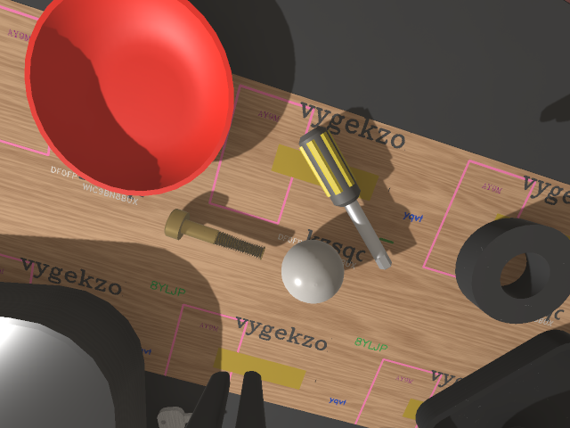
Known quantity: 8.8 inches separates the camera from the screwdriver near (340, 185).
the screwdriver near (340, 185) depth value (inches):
8.8
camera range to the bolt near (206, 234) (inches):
9.4
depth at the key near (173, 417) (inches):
11.5
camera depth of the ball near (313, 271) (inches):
8.4
